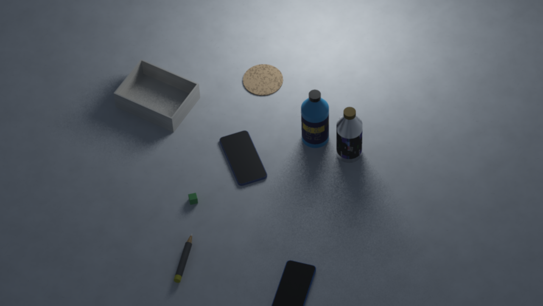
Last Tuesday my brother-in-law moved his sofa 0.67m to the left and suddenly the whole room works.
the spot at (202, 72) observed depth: 4.29m
